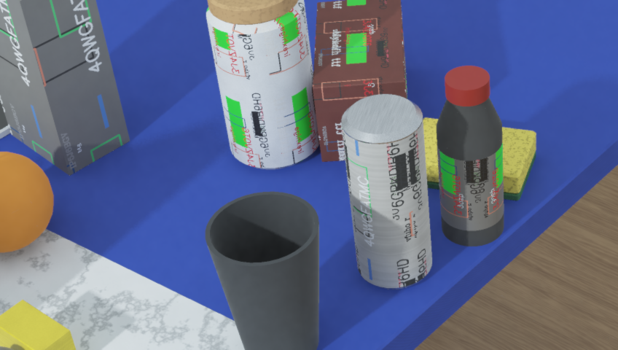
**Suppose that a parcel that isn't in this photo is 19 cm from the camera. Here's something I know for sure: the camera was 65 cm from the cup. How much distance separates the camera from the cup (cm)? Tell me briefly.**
The depth is 65 cm.

